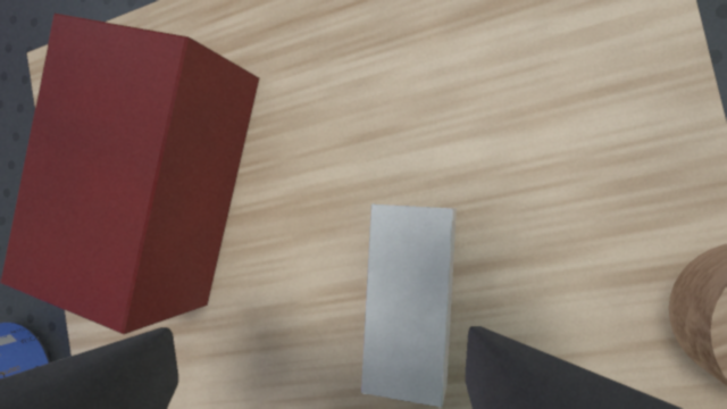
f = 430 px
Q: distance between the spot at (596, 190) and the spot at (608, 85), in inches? Approx. 1.4 inches
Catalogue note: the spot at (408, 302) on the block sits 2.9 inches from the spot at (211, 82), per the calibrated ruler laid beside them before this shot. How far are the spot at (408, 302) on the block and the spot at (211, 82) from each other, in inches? 2.9 inches
